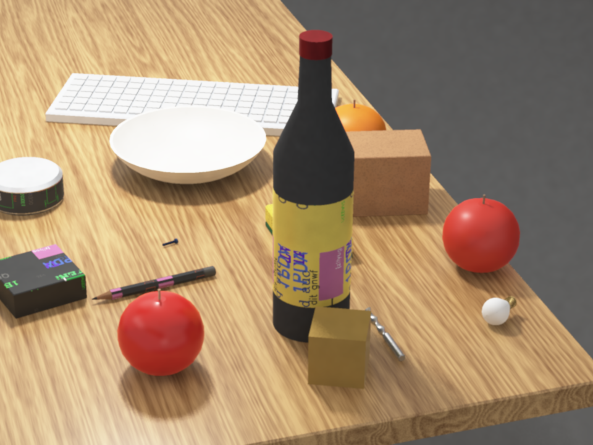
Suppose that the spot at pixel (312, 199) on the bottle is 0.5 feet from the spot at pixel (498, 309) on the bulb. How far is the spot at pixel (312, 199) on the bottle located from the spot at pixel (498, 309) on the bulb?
0.5 feet
